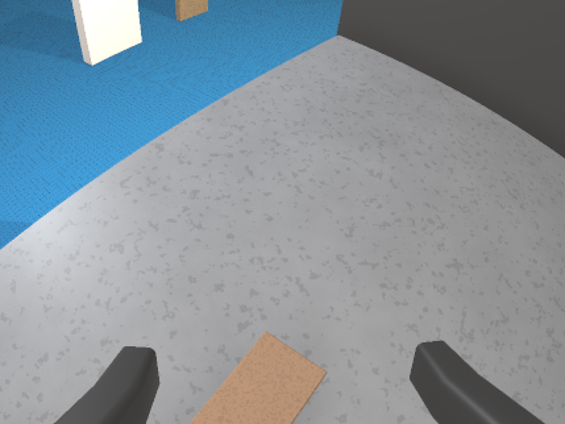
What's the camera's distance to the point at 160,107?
1.402 m.

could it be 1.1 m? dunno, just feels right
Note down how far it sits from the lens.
1.402 m.

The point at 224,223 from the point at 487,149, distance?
0.317 m.

